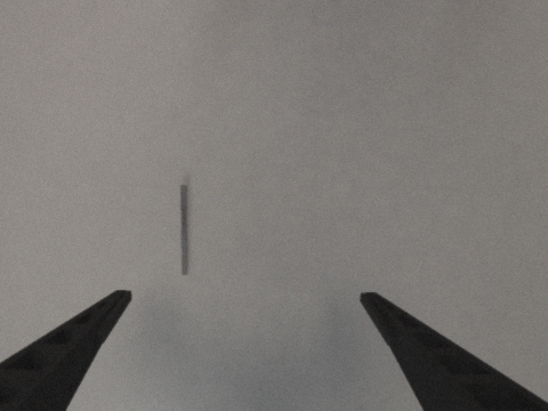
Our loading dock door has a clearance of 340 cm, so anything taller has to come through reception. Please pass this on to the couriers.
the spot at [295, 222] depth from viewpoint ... 18.3 cm
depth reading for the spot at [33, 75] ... 15.4 cm
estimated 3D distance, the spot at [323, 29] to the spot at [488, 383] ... 15.4 cm
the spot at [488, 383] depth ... 9 cm
